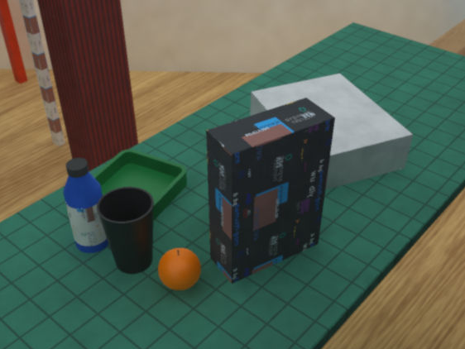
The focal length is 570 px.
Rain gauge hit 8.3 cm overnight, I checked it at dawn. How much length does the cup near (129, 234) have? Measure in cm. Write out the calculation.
Depth ≈ 82.7 cm
Edge pixels: (125, 187), (125, 272)
Size in the image = 272 − 187 = 85 px
Real size = depth × size in the image ÷ focal length = 82.7 × 85 ÷ 570 = 12.3 cm
